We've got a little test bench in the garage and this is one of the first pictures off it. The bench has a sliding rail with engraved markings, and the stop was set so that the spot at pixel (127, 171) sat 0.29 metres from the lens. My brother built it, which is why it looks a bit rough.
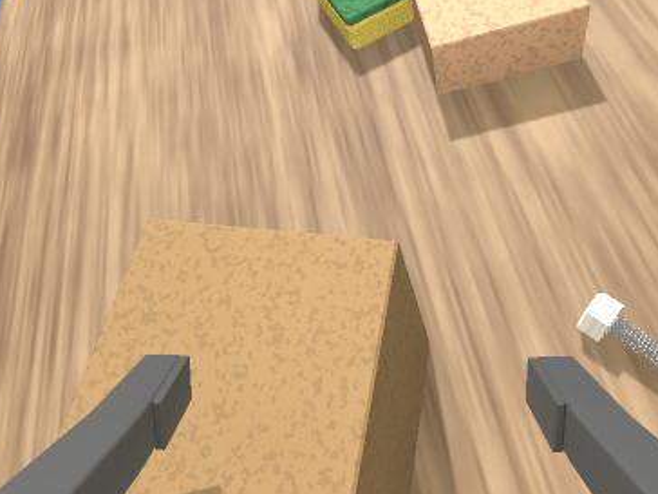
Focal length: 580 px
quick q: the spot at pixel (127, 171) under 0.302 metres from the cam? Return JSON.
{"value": true}
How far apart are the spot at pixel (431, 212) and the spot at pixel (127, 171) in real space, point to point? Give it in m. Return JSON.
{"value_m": 0.152}
